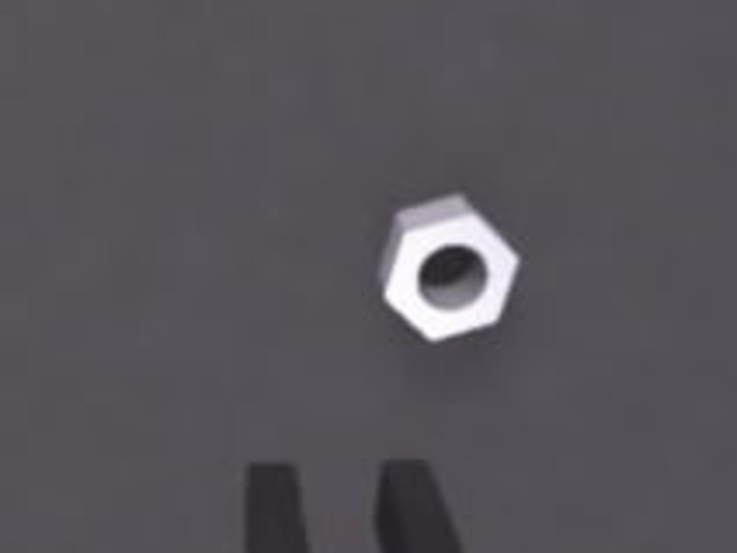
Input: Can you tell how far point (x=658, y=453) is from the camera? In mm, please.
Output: 215 millimetres
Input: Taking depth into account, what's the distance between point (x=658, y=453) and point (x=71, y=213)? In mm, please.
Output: 171 millimetres
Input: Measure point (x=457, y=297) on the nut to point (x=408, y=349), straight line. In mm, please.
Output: 21 millimetres
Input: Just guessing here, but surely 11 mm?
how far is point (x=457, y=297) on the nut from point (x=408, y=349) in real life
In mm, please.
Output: 21 millimetres
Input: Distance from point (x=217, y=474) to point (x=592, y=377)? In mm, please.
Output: 102 millimetres
